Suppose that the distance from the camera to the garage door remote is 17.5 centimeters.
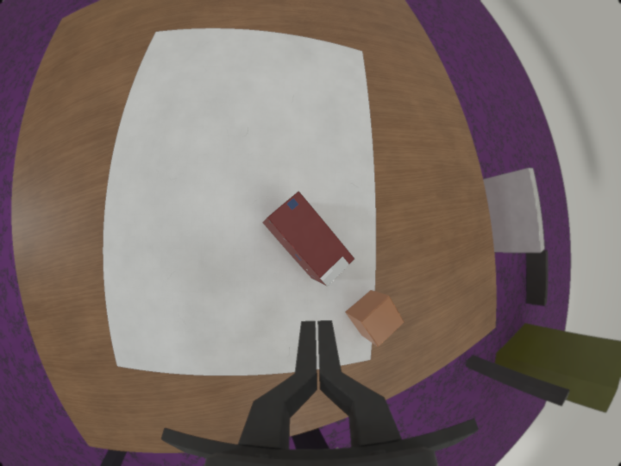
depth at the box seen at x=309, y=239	19.7 centimeters
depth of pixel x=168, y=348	20.2 centimeters
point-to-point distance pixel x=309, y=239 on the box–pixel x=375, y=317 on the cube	10.6 centimeters
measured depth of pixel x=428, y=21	141.5 centimeters
